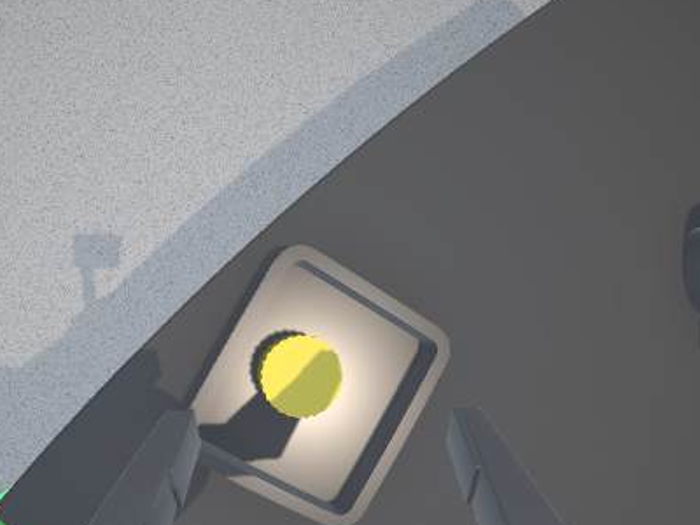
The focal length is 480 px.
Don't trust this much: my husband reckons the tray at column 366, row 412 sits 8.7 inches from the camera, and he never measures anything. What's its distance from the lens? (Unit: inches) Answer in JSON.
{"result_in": 9.7}
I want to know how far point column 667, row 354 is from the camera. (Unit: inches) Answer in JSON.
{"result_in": 12.6}
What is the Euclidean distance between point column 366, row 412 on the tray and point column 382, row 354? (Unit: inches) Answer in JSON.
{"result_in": 1.3}
